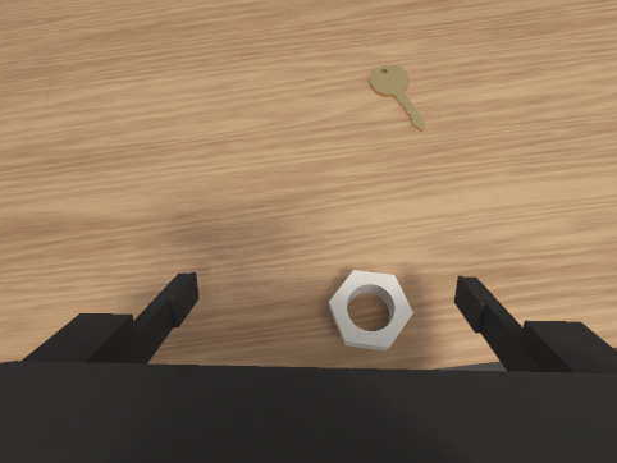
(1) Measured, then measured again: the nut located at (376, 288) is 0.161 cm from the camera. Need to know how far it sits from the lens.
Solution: 0.161 cm can't be right. It looks like about 0.161 m.
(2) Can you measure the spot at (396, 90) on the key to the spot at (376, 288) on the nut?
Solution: 0.129 m
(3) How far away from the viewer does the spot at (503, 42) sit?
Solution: 0.232 m
